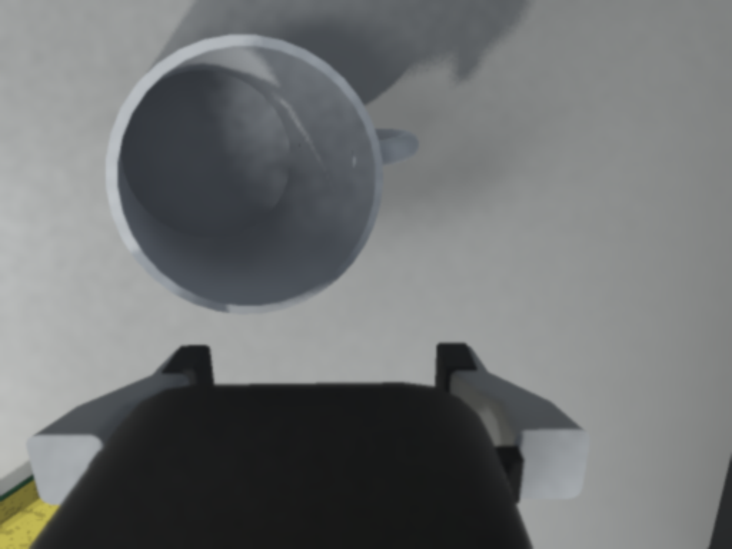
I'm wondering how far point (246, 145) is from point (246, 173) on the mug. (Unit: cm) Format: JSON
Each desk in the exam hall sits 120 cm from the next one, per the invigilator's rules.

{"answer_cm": 1.5}

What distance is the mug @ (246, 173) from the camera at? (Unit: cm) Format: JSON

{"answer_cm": 27.1}

